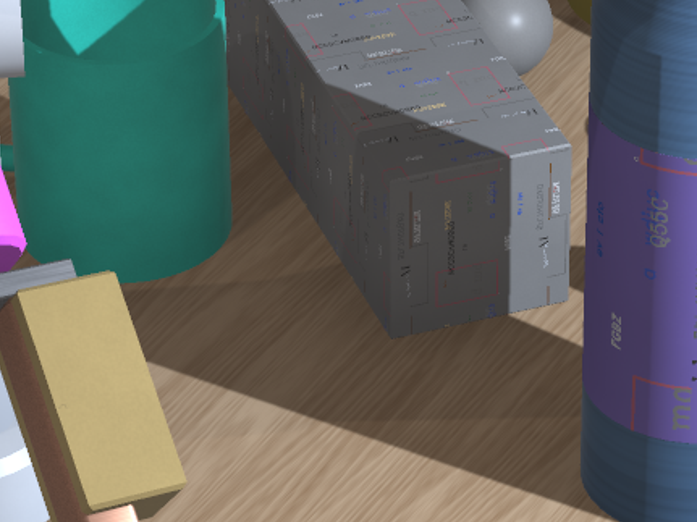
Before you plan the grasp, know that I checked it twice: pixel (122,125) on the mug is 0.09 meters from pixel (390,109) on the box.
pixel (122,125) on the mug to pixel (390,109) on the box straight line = 0.09 meters.
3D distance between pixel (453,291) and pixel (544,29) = 0.16 meters.
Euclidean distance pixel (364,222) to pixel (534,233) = 0.06 meters.
